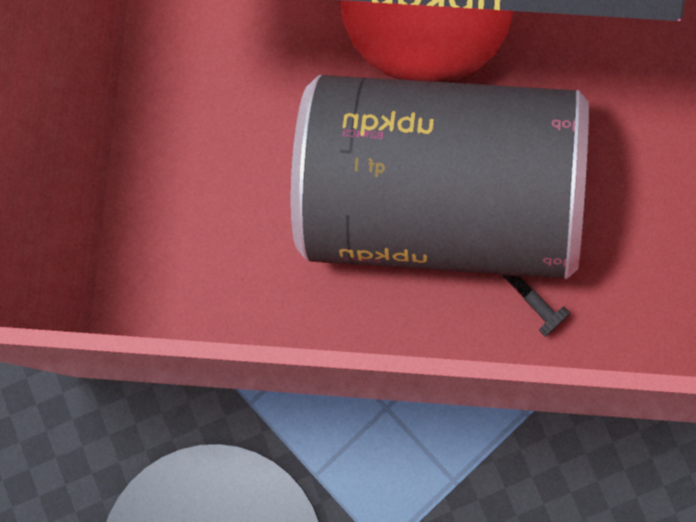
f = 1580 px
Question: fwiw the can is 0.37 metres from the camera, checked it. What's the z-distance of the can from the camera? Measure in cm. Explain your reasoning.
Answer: Distance ≈ 37.0 cm (as stated)
There's nothing to calculate: the depth is 37.0 cm.
